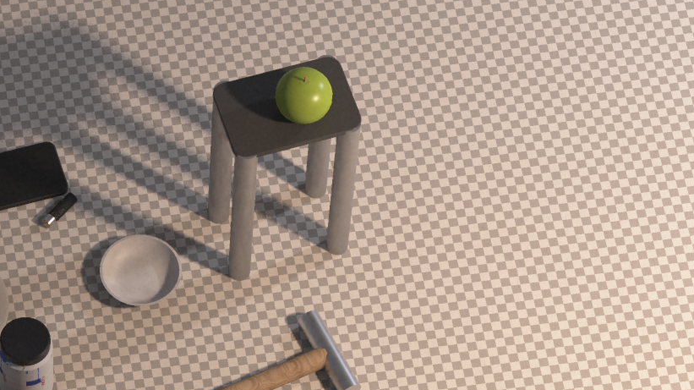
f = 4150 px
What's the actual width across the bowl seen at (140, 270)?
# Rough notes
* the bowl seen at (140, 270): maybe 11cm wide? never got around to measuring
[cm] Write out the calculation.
Distance ≈ 491.0 cm
Edge pixels: (100, 270), (181, 270)
Span in the image = 181 - 100 = 81 px
Real span = distance · span in the image / focal length = 491.0 · 81 / 4150 = 9.6 cm
